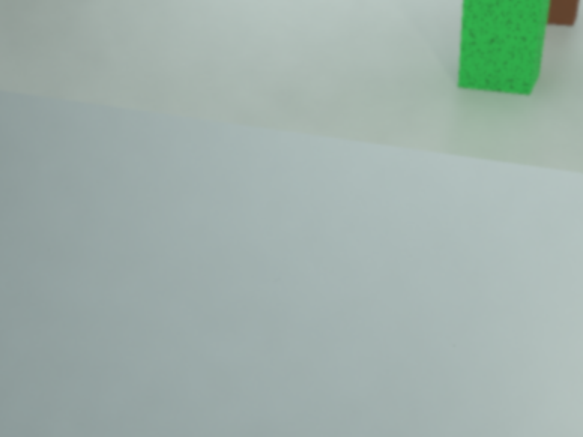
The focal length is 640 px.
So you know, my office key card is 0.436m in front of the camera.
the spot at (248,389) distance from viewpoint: 0.235m
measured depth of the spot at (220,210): 0.346m
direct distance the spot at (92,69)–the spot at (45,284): 2.656m
